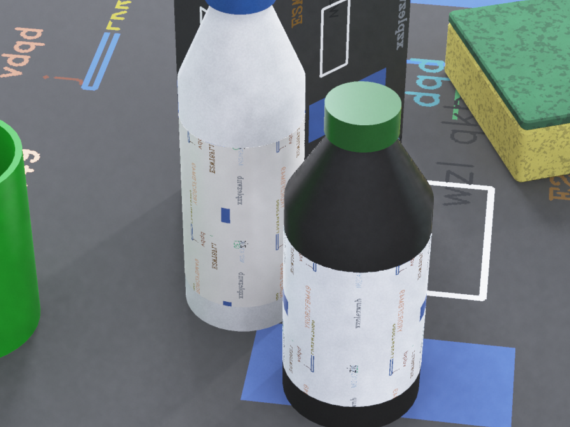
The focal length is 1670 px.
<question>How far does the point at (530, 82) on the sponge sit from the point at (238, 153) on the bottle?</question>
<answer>0.217 m</answer>
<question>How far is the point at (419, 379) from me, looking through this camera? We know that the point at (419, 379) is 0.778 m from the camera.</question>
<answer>0.778 m</answer>
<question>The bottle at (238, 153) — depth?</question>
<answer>0.746 m</answer>
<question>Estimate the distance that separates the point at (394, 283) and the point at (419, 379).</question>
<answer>0.084 m</answer>
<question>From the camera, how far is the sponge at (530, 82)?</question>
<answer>0.909 m</answer>
